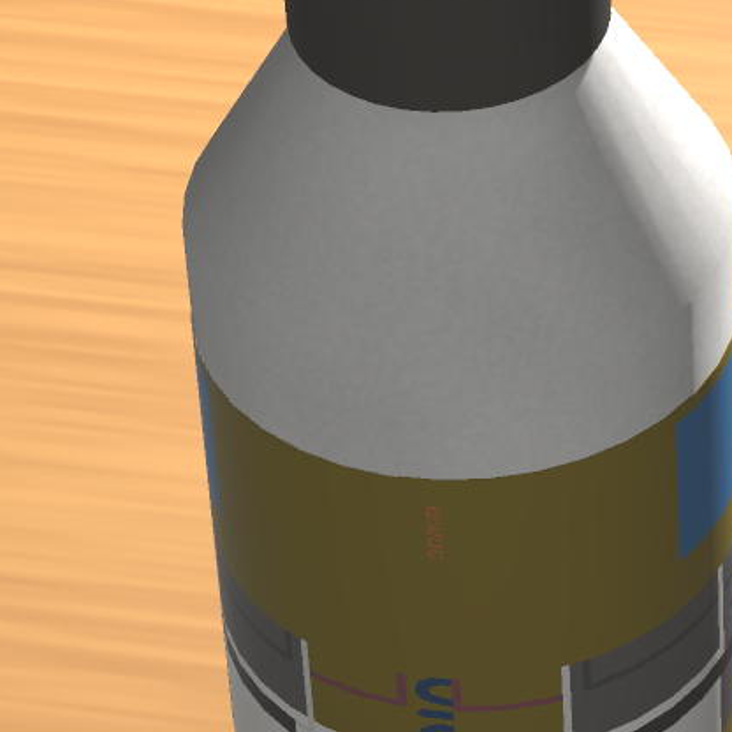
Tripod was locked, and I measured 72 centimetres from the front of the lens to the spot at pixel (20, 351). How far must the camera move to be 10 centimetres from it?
62 centimetres.
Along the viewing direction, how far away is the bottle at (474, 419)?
57 centimetres.
